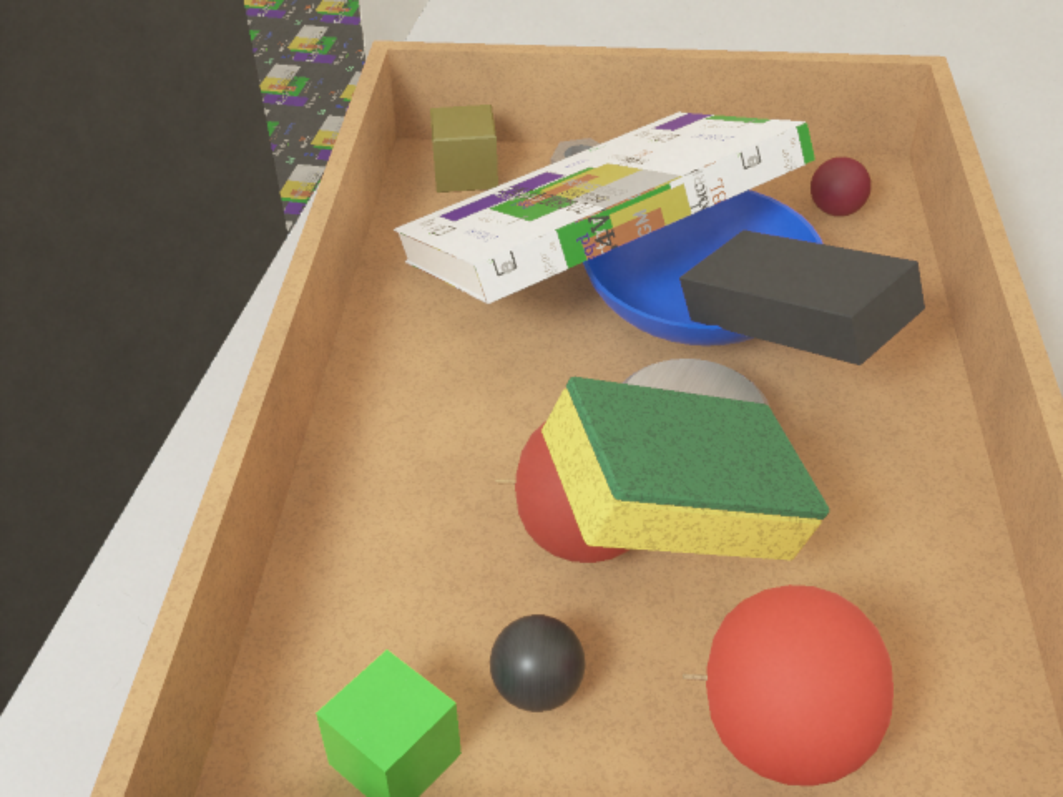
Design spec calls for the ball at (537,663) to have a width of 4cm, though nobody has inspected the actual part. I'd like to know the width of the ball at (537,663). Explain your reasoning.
Depth ≈ 52.4 cm
Edges: (490, 663), (585, 663)
Size in the image = 585 - 490 = 95 px
Focal length ≈ 1200 px
Real size = depth * size in the image / focal length = 52.4 * 95 / 1200 = 4.1 cm
